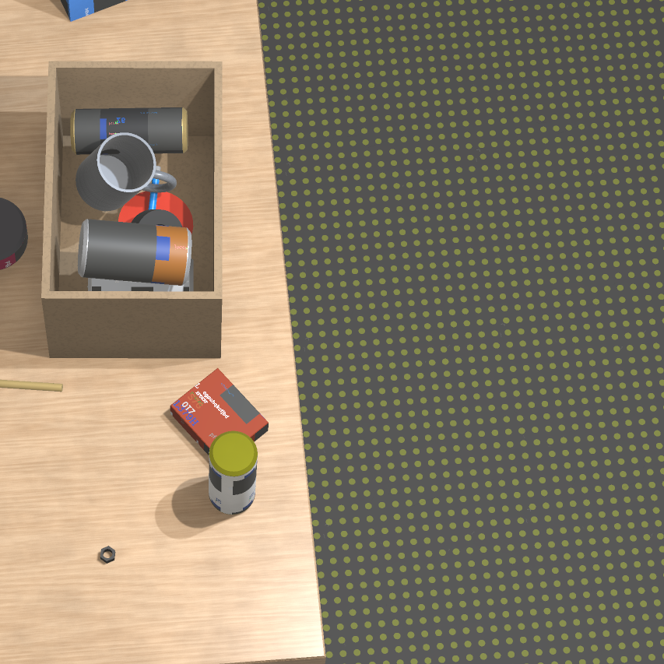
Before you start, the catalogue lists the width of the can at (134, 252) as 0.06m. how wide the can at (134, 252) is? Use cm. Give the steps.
True size = 6.0 cm (as stated)
No estimate is needed, so the answer is 6.0 cm.
